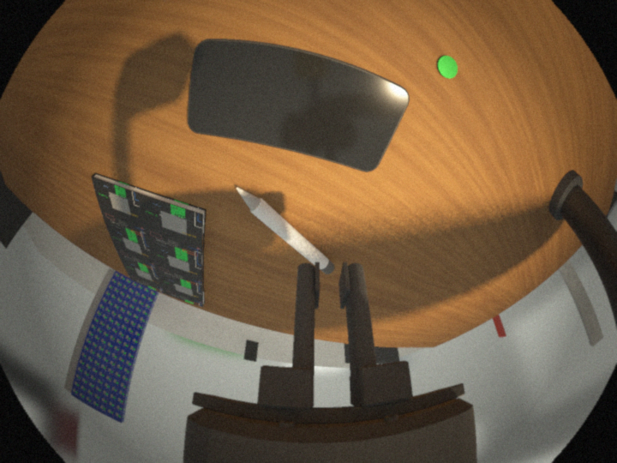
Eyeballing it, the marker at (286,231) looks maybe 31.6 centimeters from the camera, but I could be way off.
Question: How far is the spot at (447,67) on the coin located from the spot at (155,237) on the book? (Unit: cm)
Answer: 34.2 centimeters

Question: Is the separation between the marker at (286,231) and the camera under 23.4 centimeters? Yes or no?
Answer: yes

